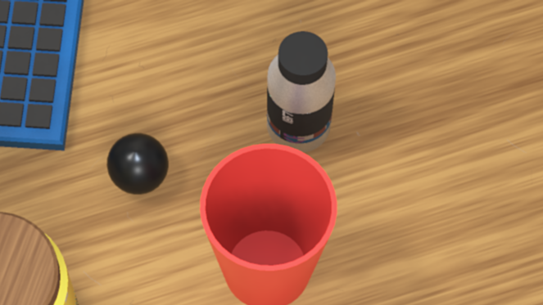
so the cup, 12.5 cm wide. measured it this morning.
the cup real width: 12.5 cm
